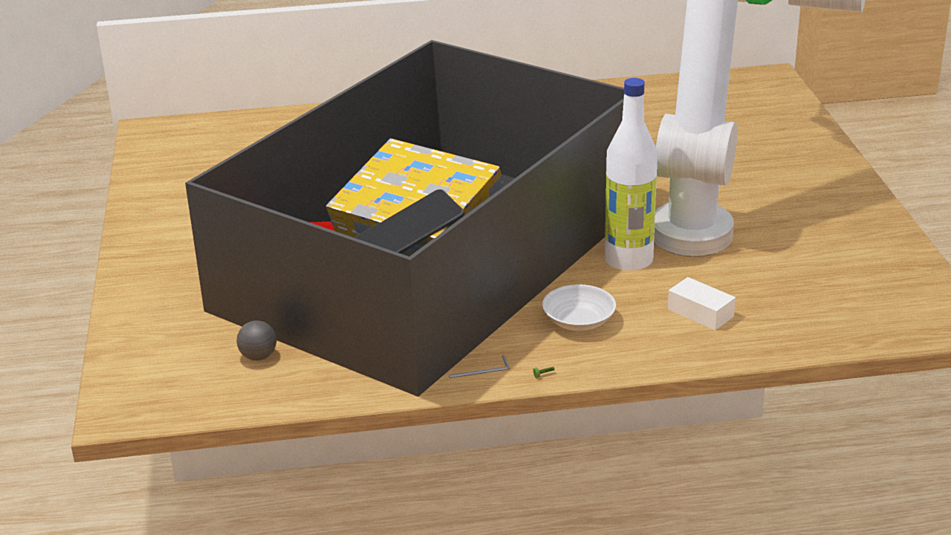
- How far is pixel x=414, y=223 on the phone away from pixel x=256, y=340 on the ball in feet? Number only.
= 1
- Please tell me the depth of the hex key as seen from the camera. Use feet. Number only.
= 7
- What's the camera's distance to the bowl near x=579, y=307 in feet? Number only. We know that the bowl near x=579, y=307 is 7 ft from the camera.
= 7
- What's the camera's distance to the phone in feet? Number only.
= 7
